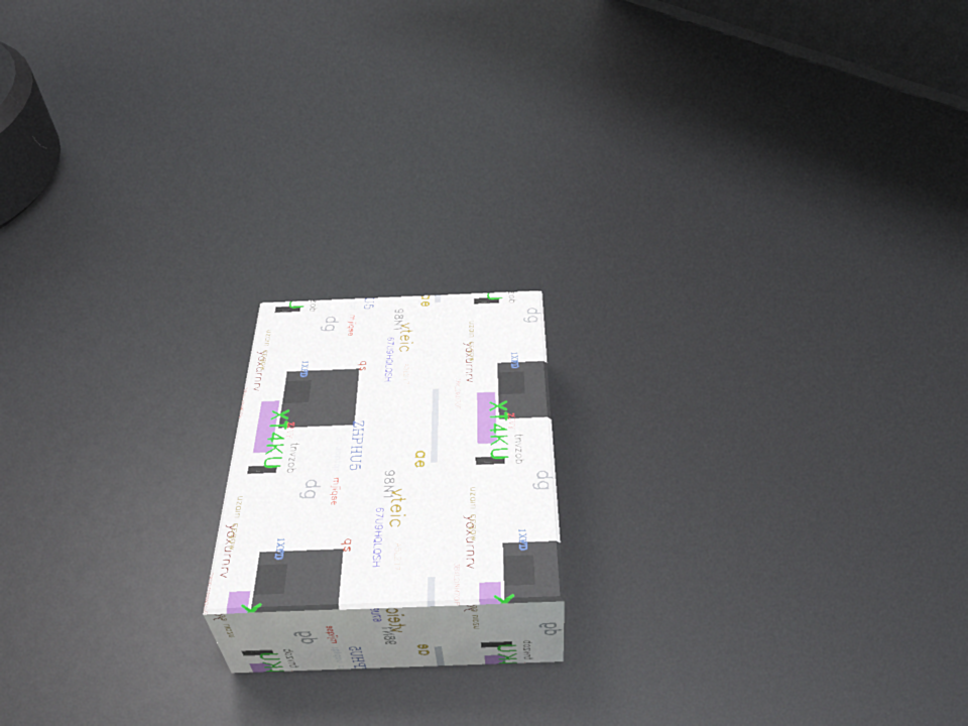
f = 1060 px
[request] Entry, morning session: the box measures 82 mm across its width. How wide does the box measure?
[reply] 82 mm
